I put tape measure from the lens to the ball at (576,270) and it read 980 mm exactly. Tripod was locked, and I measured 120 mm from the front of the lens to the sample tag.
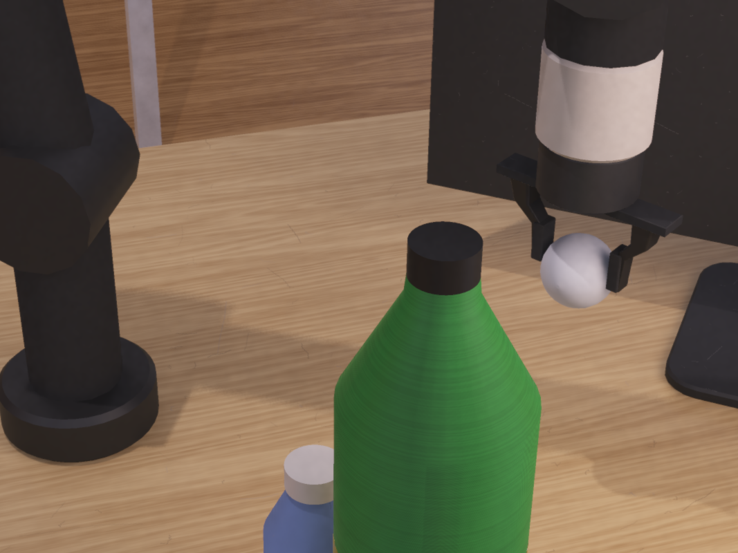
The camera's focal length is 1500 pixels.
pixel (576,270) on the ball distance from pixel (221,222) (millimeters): 519
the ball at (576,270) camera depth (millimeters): 980
